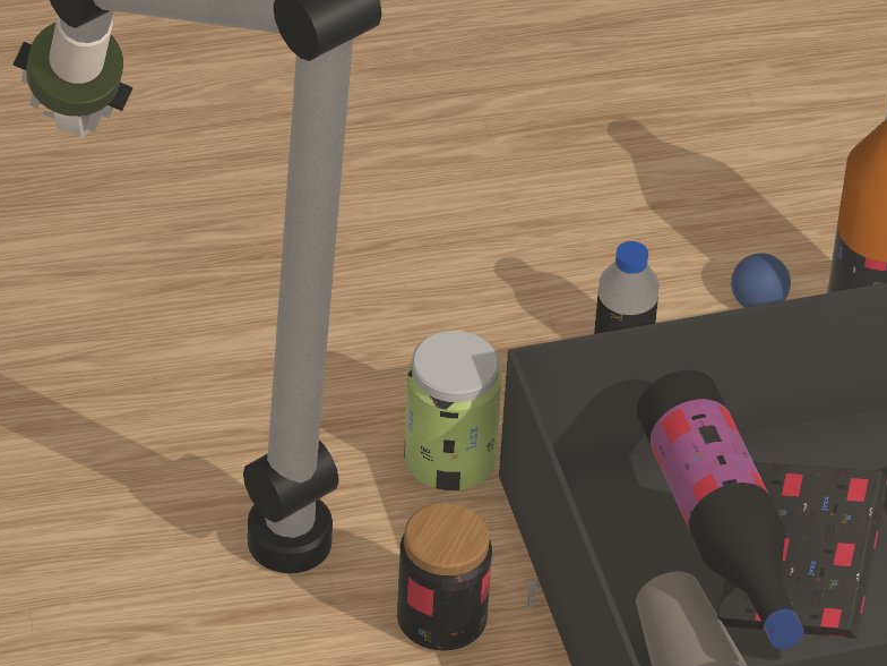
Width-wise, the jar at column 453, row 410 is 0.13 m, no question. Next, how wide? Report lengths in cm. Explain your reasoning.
Physical span = 13.0 cm (from the question)
There's nothing to calculate: the width is 13.0 cm.
